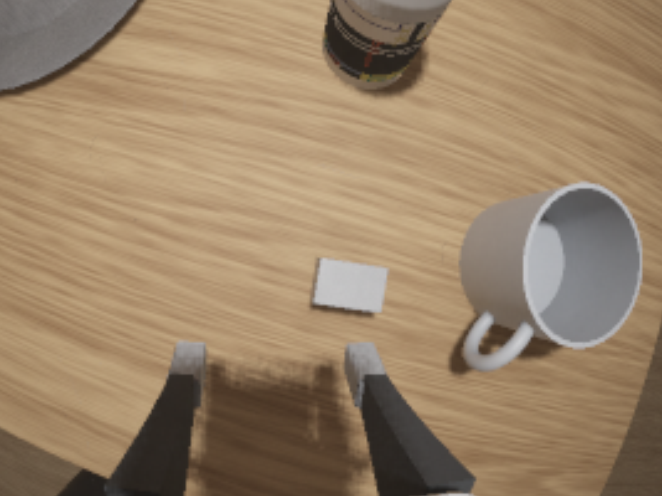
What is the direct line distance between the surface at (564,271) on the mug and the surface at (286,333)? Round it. approx. 21 cm
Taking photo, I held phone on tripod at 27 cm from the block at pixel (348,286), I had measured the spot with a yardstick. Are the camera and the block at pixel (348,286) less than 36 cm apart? yes
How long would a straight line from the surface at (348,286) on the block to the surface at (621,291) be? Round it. approx. 17 cm
